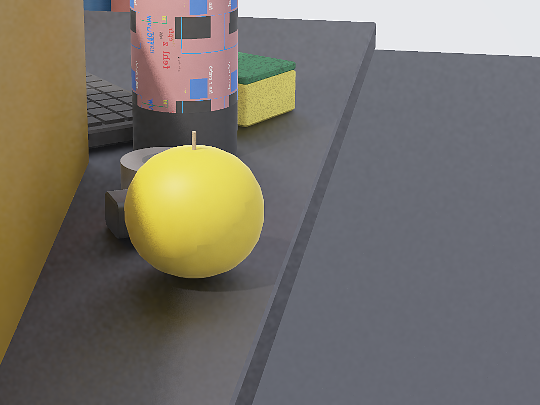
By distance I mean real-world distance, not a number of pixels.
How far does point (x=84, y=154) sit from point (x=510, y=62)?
430.4 cm

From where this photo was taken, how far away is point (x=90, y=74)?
111.9 cm

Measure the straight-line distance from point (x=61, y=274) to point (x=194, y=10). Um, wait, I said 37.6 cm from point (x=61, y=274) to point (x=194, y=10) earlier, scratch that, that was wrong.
23.7 cm

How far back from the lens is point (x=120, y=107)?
100.8 cm

